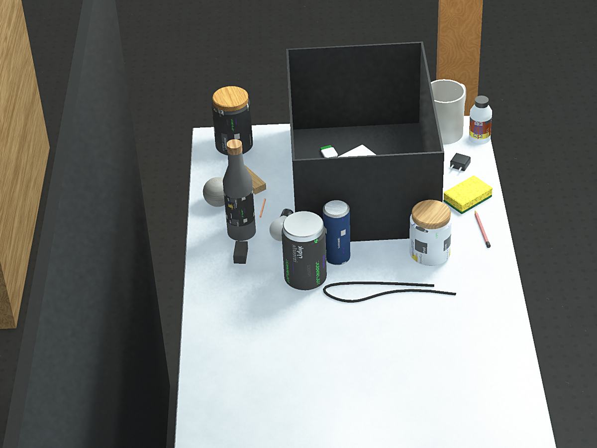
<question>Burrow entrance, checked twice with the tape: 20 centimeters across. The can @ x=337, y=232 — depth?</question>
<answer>approx. 278 centimeters</answer>
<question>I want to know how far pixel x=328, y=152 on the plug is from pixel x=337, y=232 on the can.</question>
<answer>approx. 37 centimeters</answer>
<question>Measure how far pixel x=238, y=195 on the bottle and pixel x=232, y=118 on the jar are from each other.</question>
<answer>approx. 29 centimeters</answer>
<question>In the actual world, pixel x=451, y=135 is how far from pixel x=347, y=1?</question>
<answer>approx. 224 centimeters</answer>
